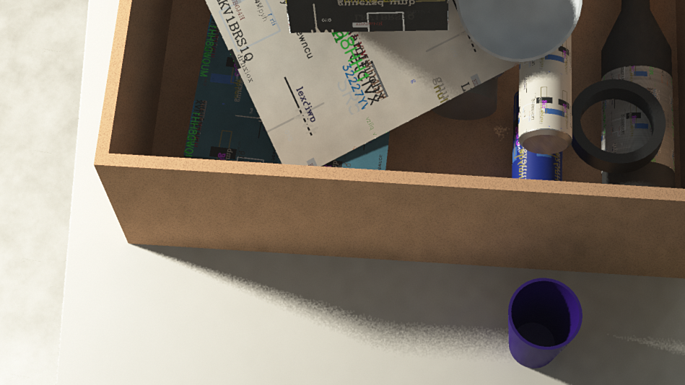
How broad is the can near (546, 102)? Around 0.05 metres
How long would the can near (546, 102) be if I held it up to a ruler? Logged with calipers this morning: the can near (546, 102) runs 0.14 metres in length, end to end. 0.14 metres
